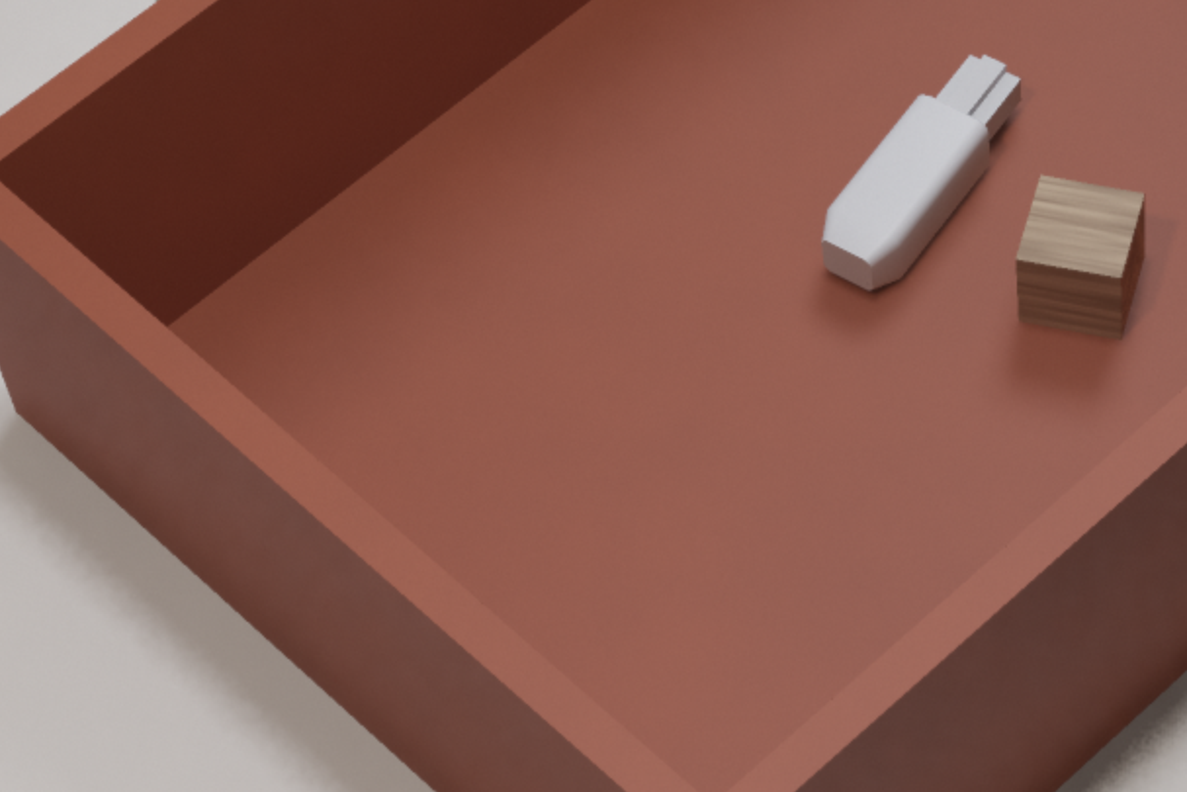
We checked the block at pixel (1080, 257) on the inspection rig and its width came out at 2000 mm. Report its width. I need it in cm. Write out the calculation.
2000 mm can't be right, so I'll go by the picture.
Depth ≈ 82.1 cm
Edges: (1020, 246), (1141, 268)
Size in pixels = √((1141 − 1020)² + (268 − 246)²) = 123 px
Focal length ≈ 4400 px
True size = depth × size in pixels ÷ focal length = 82.1 × 123 ÷ 4400 = 2.3 cm
